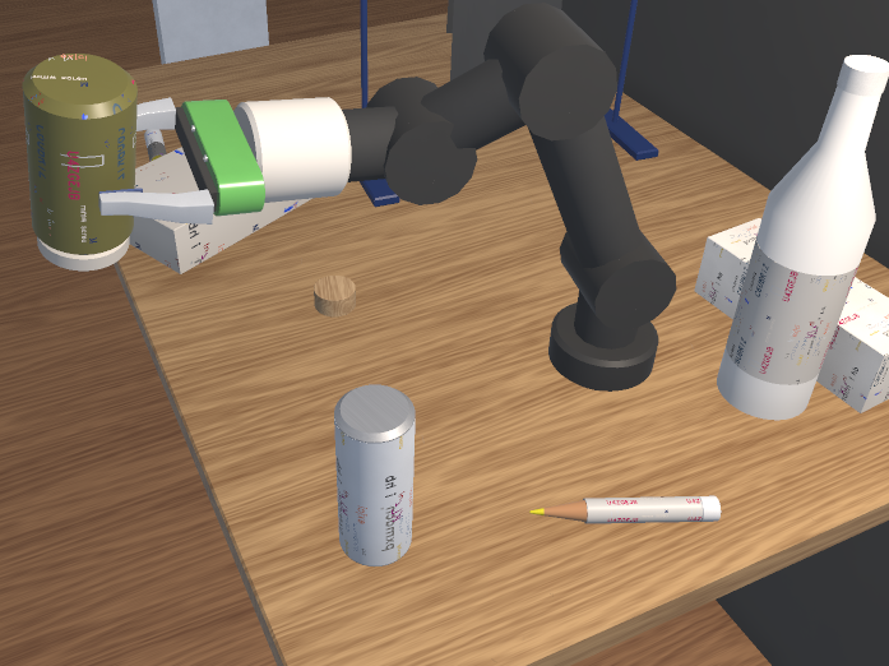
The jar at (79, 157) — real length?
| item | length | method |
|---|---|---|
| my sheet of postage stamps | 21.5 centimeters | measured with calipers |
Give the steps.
Distance ≈ 63.2 cm
Edges: (80, 54), (80, 269)
Size in pixels = 269 − 54 = 215 px
Focal length ≈ 960 px
Physical size = distance × size in pixels ÷ focal length = 63.2 × 215 ÷ 960 = 14.2 cm
